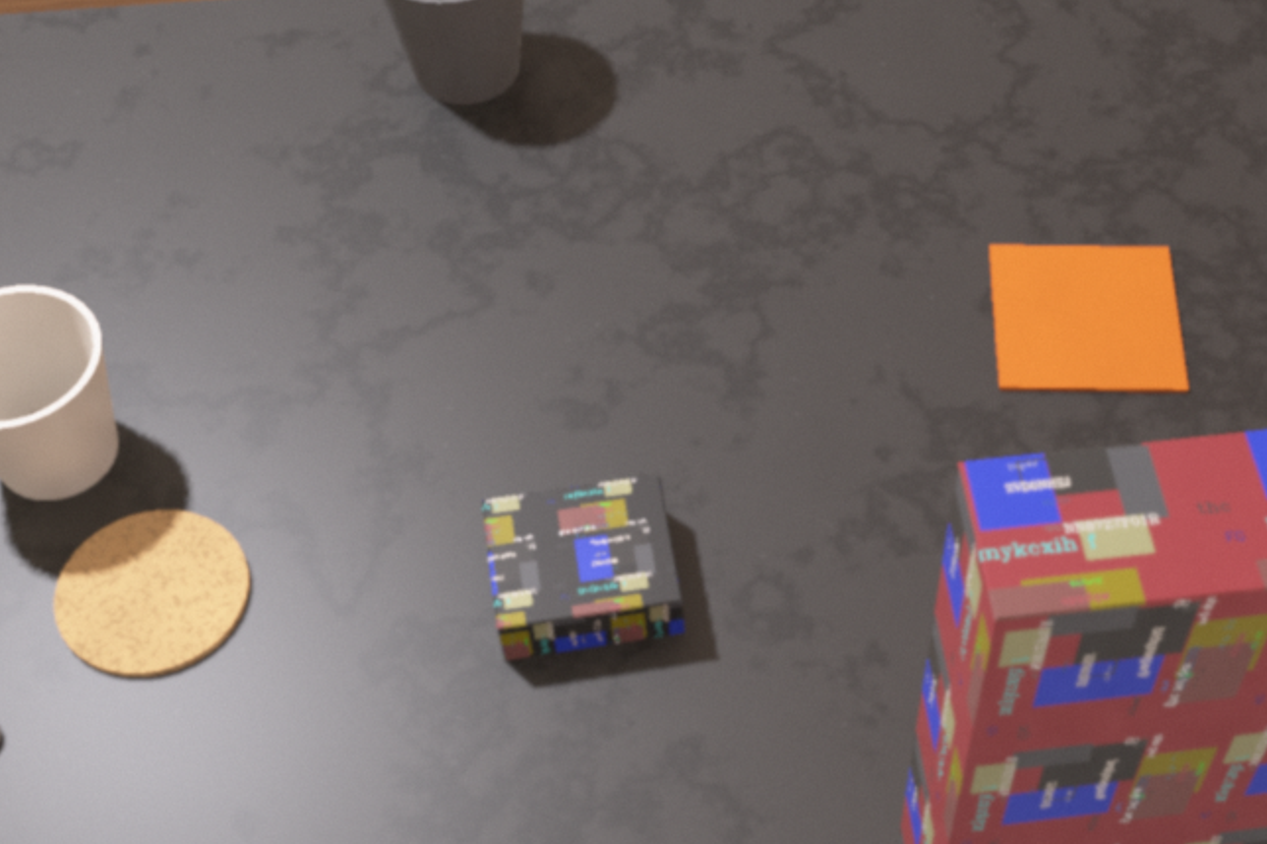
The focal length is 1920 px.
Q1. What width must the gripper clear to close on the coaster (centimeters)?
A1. 8.8 centimeters.

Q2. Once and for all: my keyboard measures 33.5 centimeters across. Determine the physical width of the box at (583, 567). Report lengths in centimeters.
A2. 8.2 centimeters.

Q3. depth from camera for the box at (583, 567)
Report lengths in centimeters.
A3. 87.6 centimeters.

